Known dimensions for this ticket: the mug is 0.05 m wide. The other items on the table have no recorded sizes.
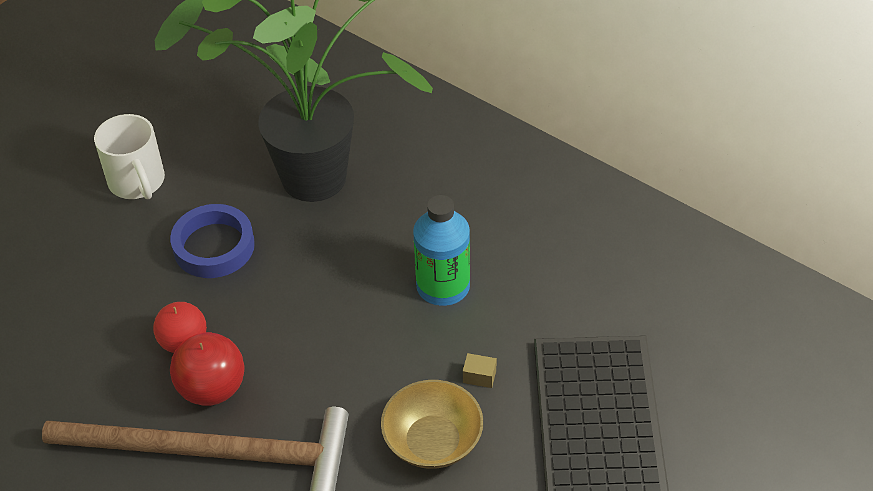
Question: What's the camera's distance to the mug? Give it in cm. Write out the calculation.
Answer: Physical span ≈ 5.0 cm (your figure)
Edge pixels: (102, 165), (158, 150)
Span in the image = sqrt((158 - 102)^2 + (165 - 150)^2) = 58 px
Focal length ≈ 1380 px
Distance = focal length * physical span / span in the image = 1380 * 5.0 / 58 = 119.0 cm
